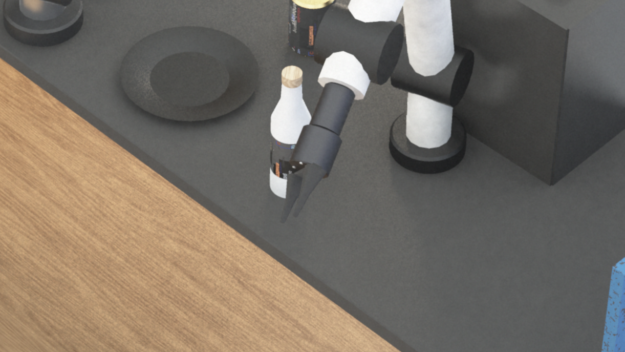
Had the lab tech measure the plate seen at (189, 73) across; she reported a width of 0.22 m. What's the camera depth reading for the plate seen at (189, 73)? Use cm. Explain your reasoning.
Actual span = 22.0 cm (your figure)
Edge pixels: (120, 73), (258, 73)
Apparent span = 258 - 120 = 138 px
Focal length ≈ 3070 px
Distance = focal length * actual span / apparent span = 3070 * 22.0 / 138 = 489.4 cm
